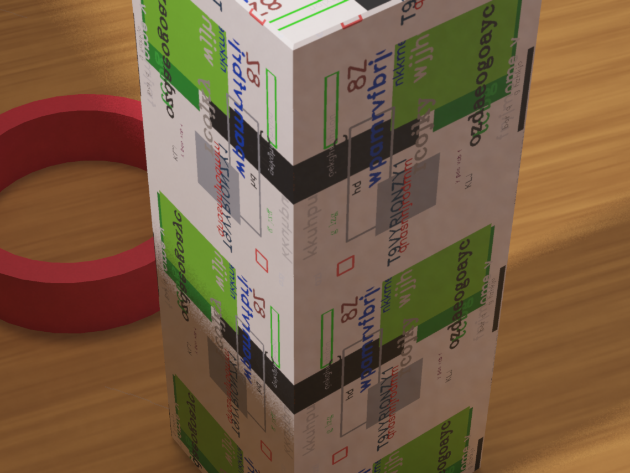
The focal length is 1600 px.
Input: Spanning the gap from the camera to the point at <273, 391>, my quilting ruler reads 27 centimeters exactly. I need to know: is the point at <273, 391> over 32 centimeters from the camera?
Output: No.
